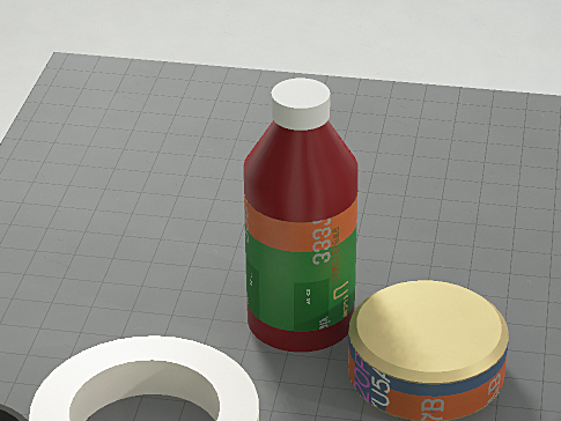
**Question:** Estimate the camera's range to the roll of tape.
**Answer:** Roughly 839 mm

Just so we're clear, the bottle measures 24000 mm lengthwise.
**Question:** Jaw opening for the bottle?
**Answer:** Roughly 59 mm

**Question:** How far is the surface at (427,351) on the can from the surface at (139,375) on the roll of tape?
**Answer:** Roughly 153 mm

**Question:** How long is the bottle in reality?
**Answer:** About 154 mm, going by the photo. Is 24000 mm a typo?

